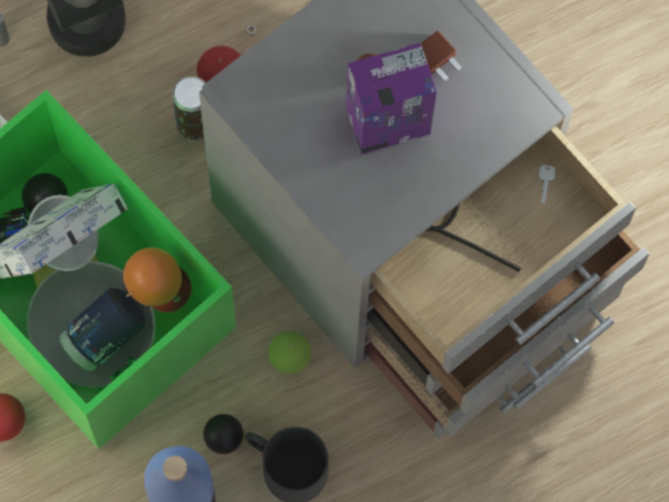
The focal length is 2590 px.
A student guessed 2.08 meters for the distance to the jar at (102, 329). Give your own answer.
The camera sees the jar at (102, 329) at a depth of 3.58 meters.
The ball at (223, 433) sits 3.59 meters from the camera.
